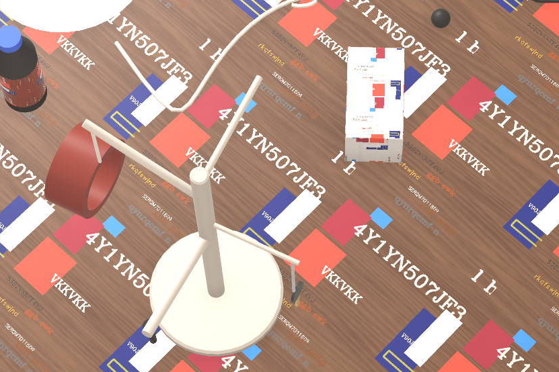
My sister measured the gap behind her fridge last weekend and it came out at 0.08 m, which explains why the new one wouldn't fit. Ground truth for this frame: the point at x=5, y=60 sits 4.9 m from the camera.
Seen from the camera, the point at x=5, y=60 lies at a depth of 4.9 m.
